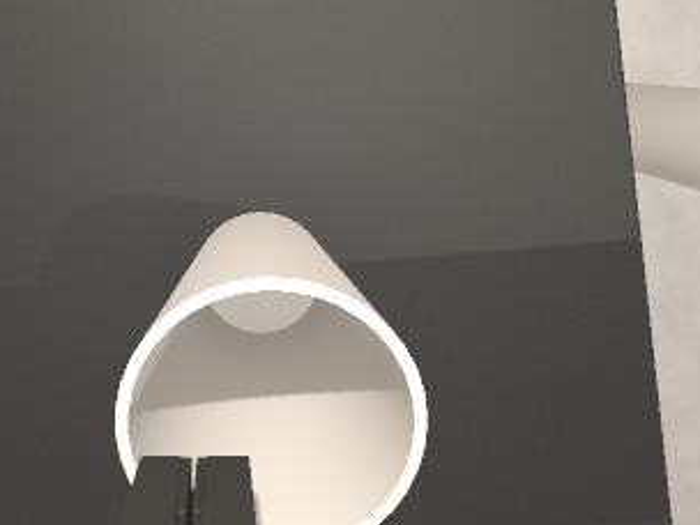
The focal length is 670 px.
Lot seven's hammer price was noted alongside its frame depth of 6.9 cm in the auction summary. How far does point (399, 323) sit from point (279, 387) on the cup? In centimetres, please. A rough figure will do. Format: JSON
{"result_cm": 7}
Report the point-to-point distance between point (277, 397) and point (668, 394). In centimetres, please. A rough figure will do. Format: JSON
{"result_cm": 113}
